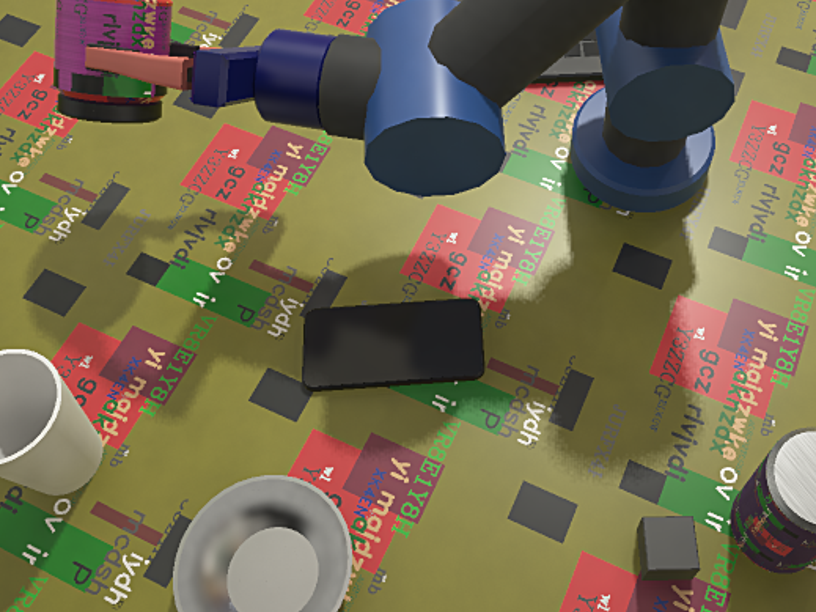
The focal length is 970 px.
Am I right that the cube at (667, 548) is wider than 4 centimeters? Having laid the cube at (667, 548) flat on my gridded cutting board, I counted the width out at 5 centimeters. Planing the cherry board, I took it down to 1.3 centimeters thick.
Yep
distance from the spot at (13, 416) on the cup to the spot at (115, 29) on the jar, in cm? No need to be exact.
It comes to 37 centimeters.
